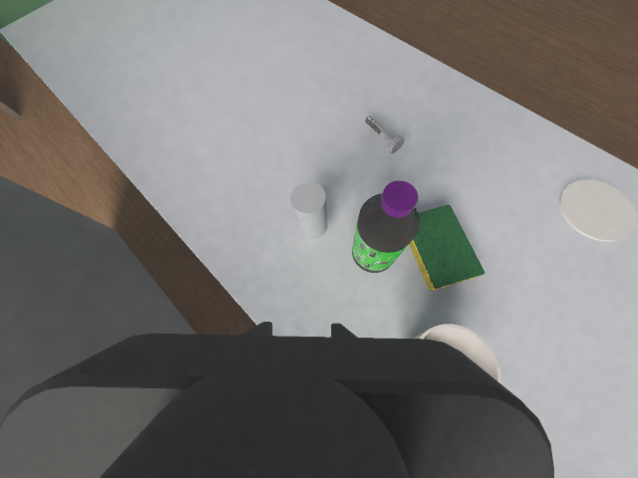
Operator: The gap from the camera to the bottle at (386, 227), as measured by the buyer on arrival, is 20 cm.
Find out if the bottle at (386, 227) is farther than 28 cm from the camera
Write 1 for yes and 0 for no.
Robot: 0
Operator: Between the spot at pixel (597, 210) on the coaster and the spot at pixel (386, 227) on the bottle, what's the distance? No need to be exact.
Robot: 30 cm
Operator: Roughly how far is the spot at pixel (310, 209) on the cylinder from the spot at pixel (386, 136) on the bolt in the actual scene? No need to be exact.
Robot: 17 cm
